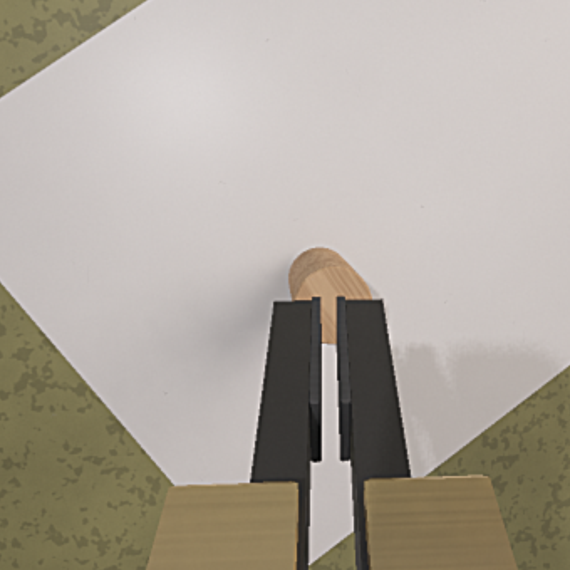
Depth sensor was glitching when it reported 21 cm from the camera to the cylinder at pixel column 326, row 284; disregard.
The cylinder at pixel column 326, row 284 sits 24.3 cm from the camera.
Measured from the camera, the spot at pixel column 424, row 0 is 28.4 cm away.
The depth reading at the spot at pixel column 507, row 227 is 31.2 cm.
